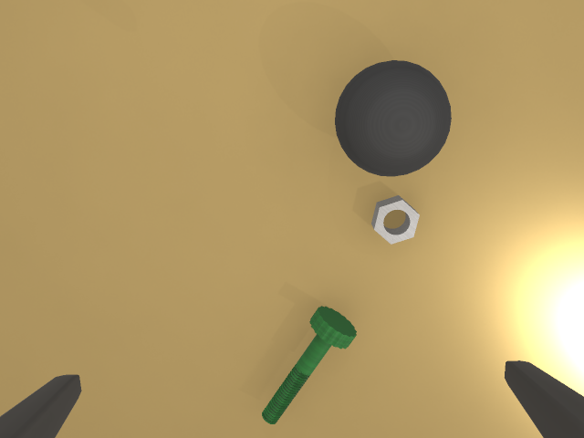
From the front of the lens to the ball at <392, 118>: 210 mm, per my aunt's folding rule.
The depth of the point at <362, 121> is 216 mm.
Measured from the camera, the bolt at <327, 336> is 271 mm away.
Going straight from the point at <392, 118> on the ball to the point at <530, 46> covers 99 mm.
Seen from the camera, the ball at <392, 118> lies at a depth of 210 mm.
